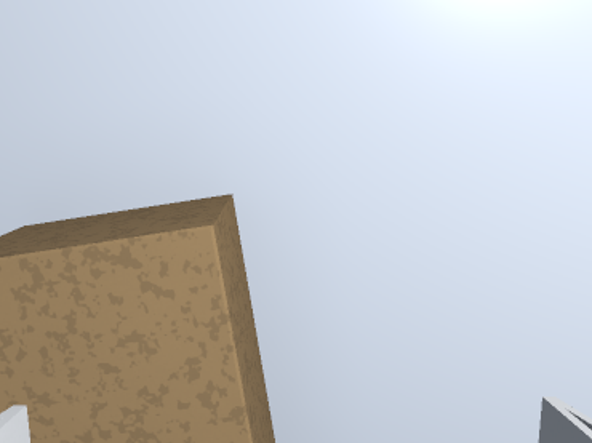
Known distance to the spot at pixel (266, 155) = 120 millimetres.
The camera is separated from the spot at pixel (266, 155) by 120 millimetres.
